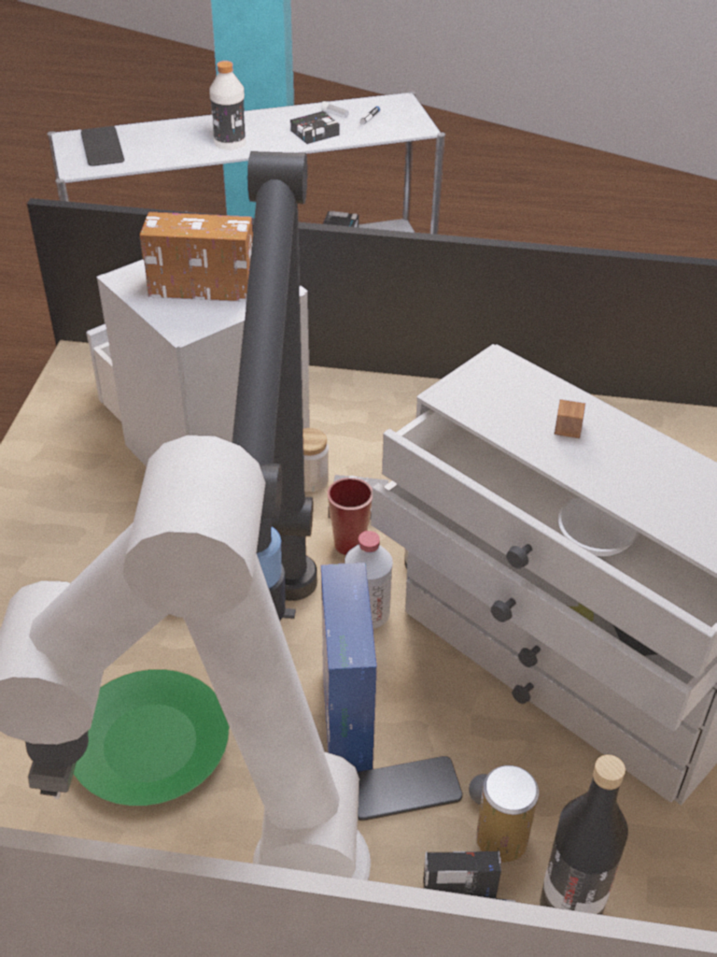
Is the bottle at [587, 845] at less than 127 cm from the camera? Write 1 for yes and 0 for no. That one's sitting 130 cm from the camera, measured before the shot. 0
